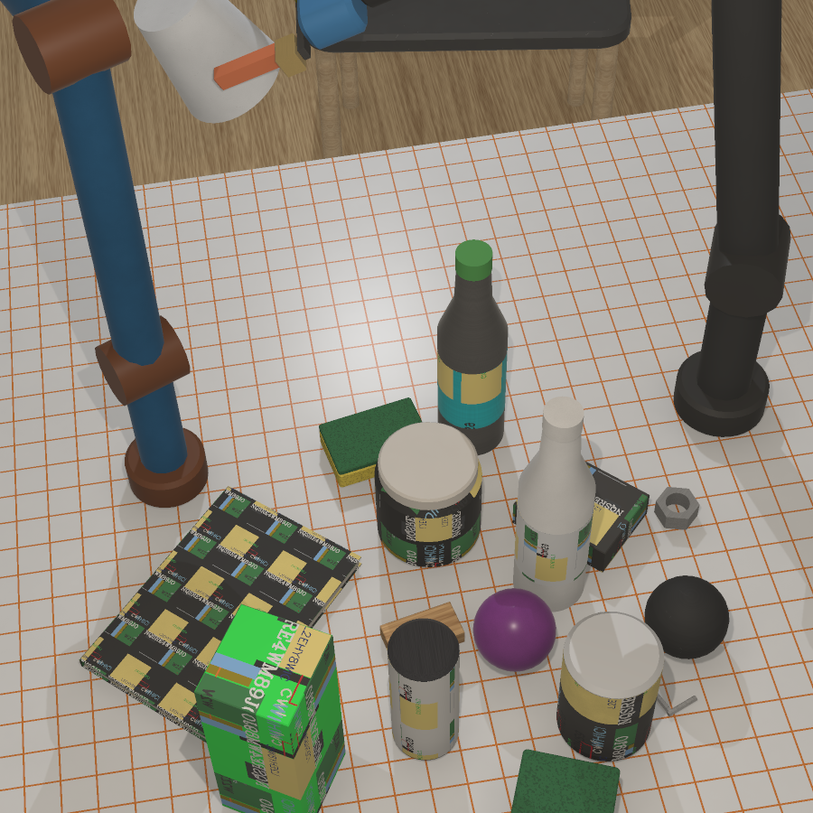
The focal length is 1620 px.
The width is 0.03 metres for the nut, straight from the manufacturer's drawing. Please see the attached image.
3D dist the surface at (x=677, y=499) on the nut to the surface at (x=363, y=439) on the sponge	0.23 metres
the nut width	0.03 metres
